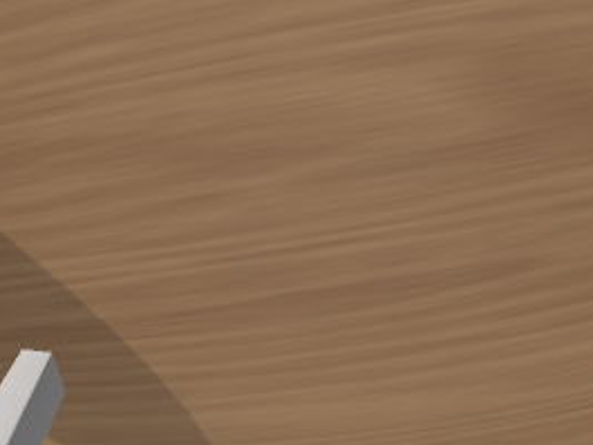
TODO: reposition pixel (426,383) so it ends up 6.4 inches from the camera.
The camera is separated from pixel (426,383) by 7.4 inches.
